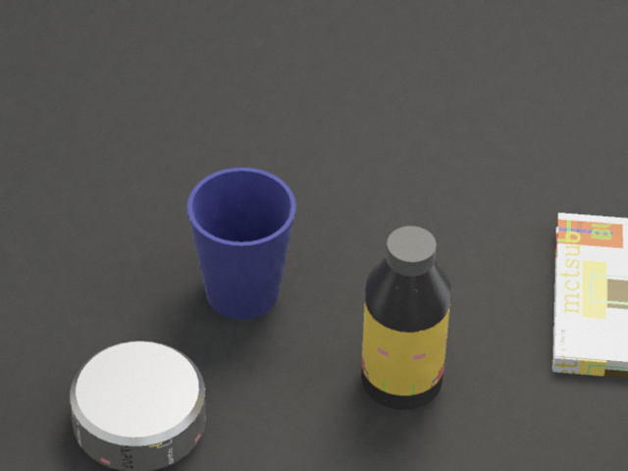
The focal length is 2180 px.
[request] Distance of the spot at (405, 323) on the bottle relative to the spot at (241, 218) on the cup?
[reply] 17 cm
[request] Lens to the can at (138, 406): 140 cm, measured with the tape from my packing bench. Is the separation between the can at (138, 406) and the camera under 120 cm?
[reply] nope
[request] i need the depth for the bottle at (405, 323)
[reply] 138 cm
